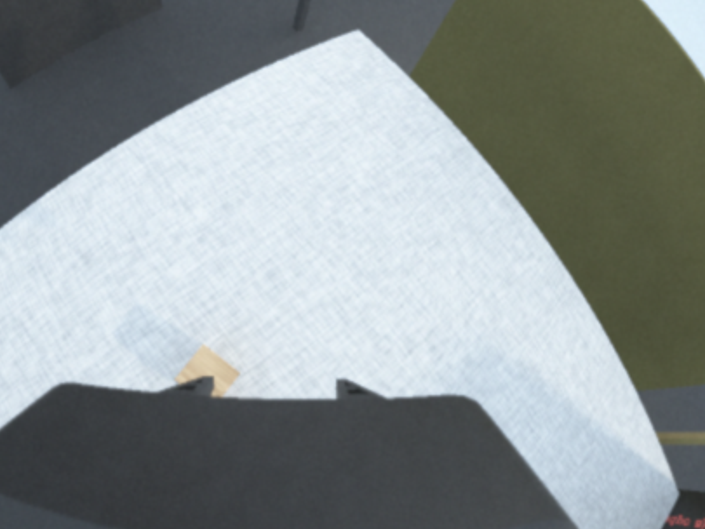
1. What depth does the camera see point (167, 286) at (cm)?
approximately 24 cm
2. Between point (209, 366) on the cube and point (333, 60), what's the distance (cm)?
approximately 28.4 cm
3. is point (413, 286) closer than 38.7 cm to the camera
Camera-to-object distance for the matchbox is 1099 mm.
yep
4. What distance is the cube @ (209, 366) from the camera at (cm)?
approximately 21 cm
